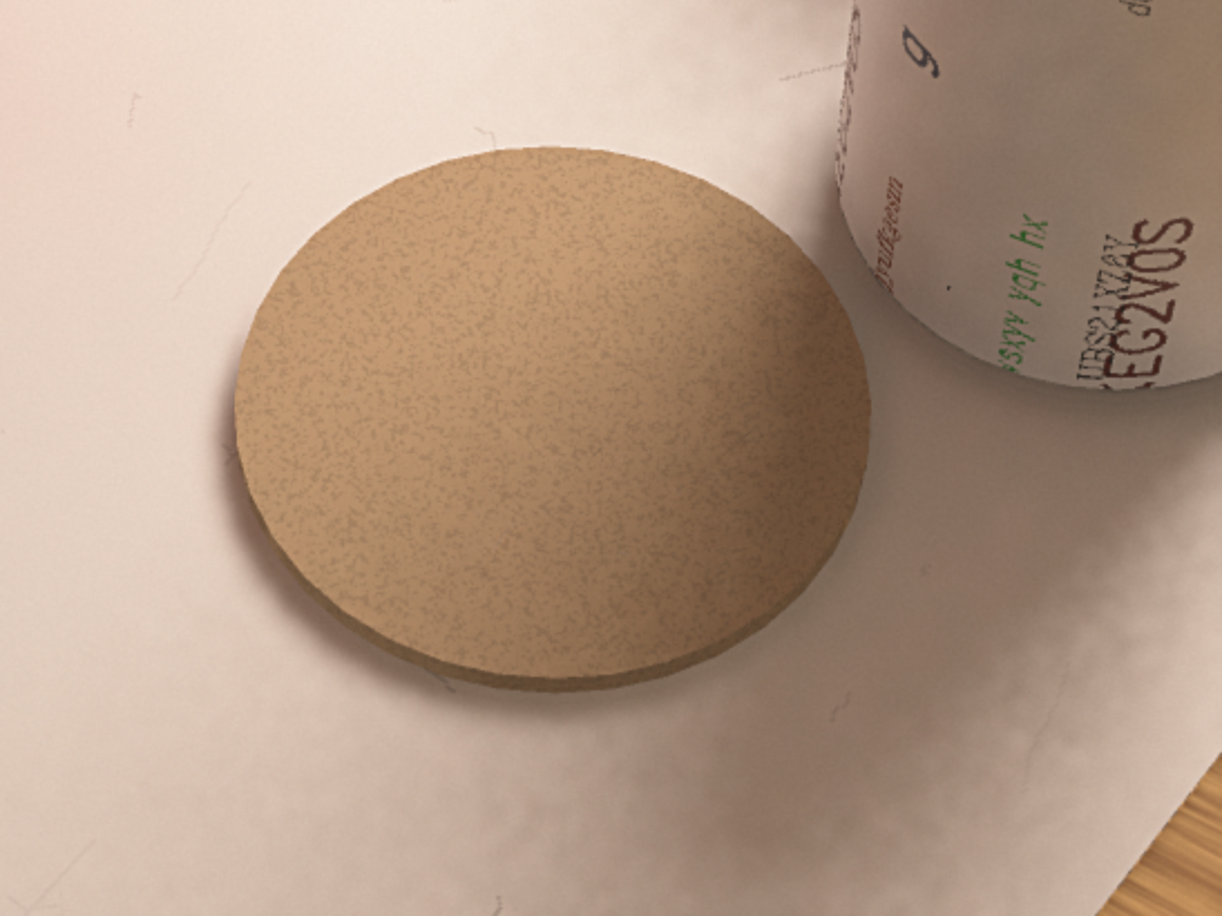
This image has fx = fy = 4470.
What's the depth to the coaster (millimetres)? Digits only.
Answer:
609
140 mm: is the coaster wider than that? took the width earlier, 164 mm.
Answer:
Yes
